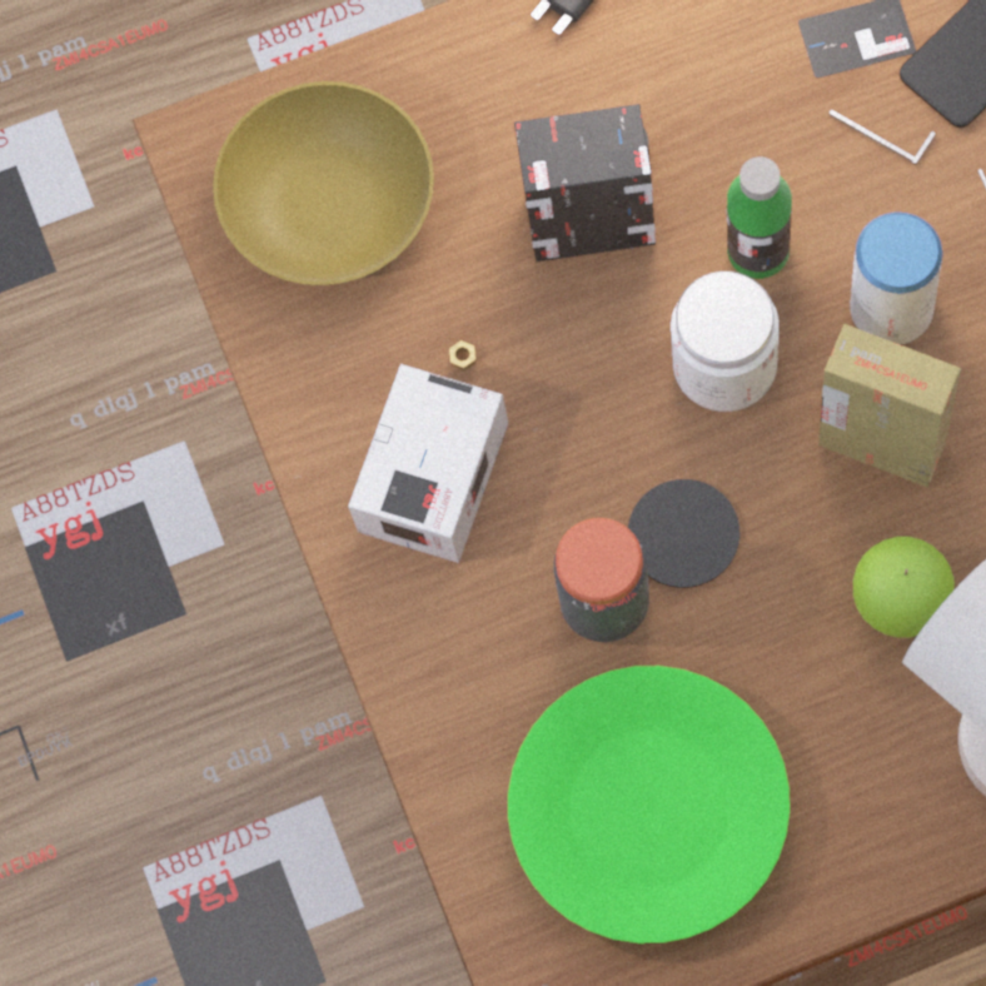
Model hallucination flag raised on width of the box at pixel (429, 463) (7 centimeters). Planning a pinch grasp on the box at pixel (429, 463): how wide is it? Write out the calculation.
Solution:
Distance from the camera ≈ 240.7 cm
Edges: (372, 443), (485, 483)
Size in pixels = √((485 - 372)² + (483 - 443)²) = 120 px
Focal length ≈ 3170 px
True size = distance from the camera × size in pixels / focal length = 240.7 × 120 / 3170 = 9.1 cm
